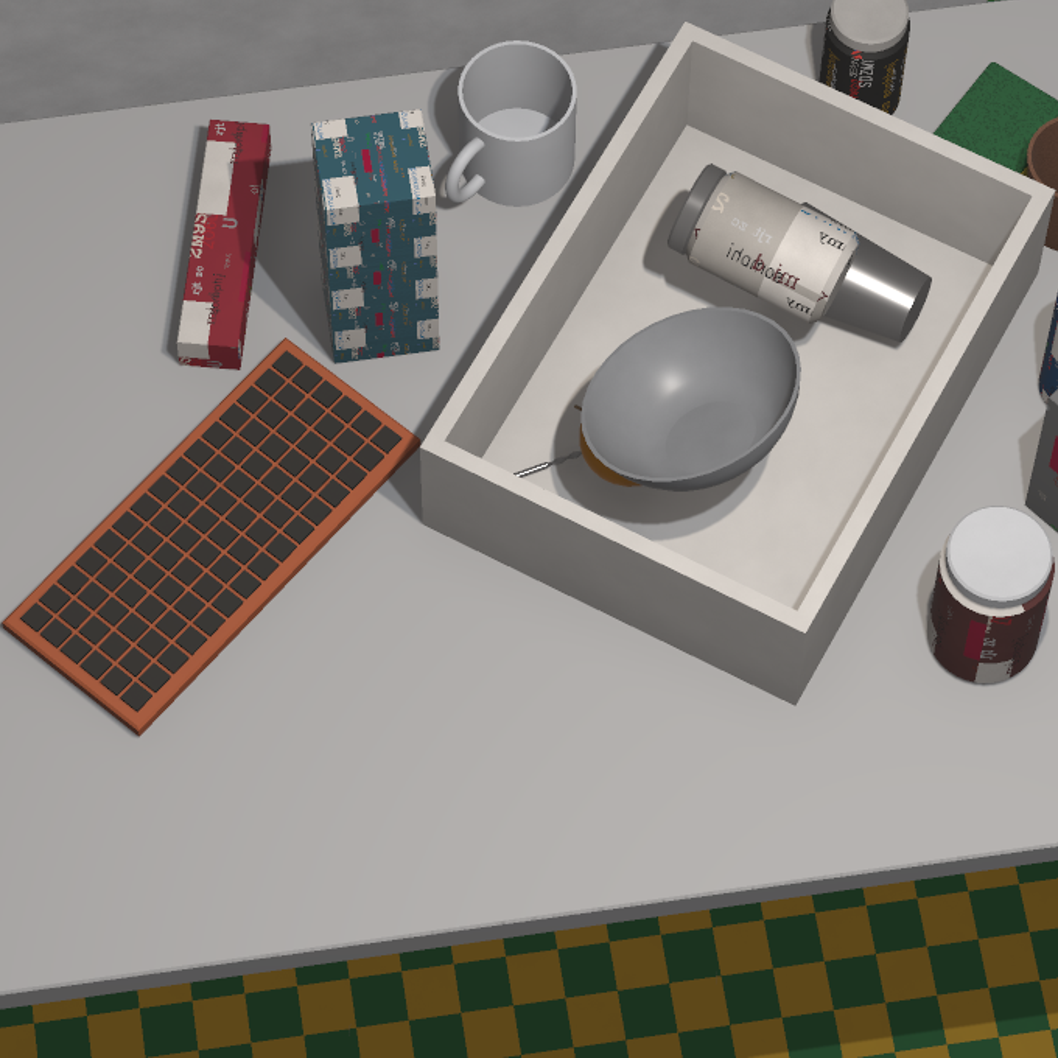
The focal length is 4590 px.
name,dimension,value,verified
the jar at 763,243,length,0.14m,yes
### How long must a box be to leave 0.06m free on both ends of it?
0.26m

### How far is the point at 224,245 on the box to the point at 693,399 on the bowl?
0.41m

